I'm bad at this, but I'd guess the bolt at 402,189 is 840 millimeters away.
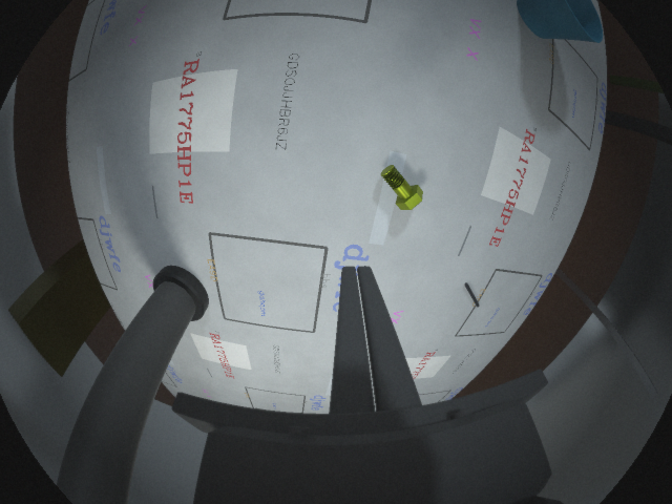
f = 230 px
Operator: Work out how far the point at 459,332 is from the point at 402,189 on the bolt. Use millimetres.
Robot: 283
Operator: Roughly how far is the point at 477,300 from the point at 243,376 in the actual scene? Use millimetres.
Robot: 454
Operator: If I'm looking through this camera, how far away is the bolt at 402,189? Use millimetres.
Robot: 193
